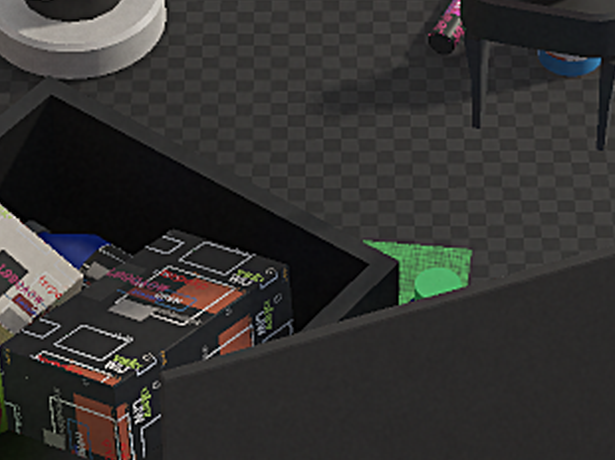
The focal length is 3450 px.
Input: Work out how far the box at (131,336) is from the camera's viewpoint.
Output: about 2.15 m
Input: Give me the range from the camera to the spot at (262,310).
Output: about 2.21 m
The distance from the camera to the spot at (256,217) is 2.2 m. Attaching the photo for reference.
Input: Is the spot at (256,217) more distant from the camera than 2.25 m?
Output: no
